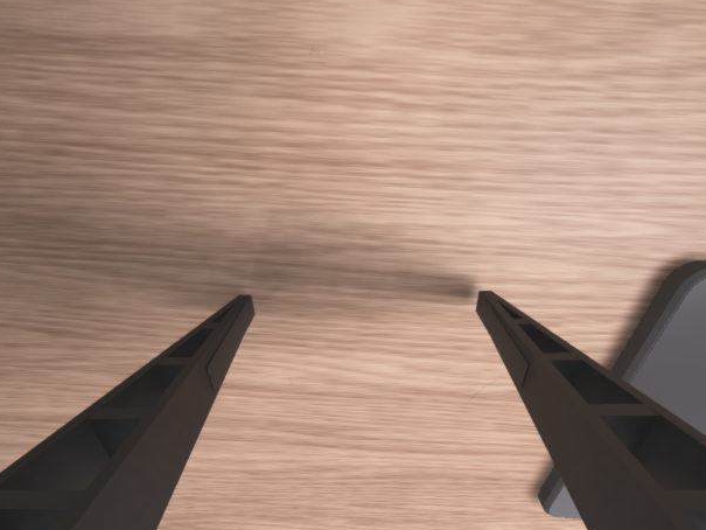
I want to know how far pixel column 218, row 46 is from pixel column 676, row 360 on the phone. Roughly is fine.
Taking depth into account, pixel column 676, row 360 on the phone and pixel column 218, row 46 are 0.18 meters apart.
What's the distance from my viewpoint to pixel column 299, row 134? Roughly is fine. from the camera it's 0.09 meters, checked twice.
Pixel column 299, row 134 sits 0.09 meters from the camera.
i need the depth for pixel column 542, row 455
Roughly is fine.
The z-distance from the camera to pixel column 542, row 455 is 0.15 meters.
